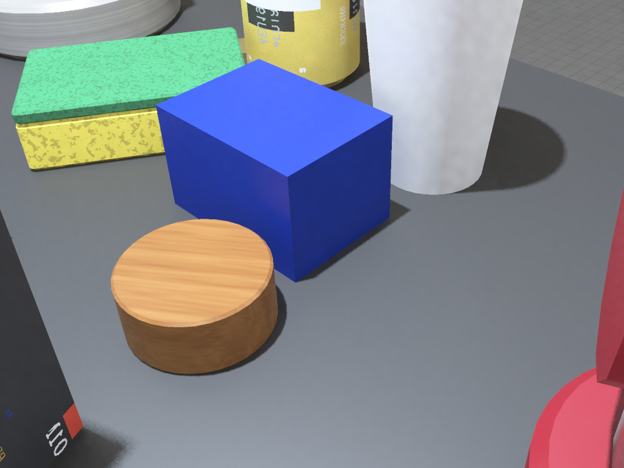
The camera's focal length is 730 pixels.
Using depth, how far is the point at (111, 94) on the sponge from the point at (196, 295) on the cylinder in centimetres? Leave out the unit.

14

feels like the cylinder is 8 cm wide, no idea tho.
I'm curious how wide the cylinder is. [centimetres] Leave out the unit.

5.3

